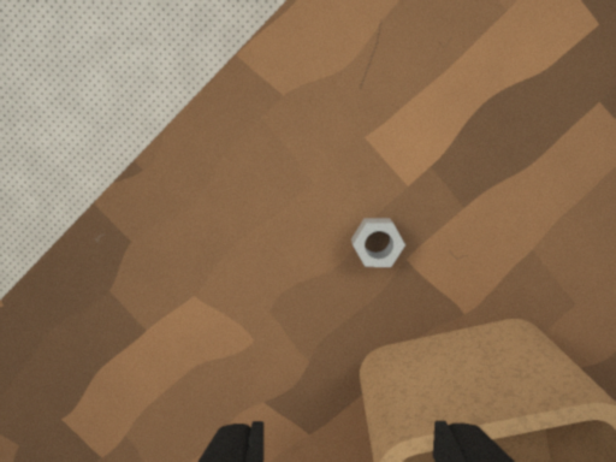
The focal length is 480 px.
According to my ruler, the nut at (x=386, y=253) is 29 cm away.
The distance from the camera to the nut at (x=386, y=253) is 29 cm.
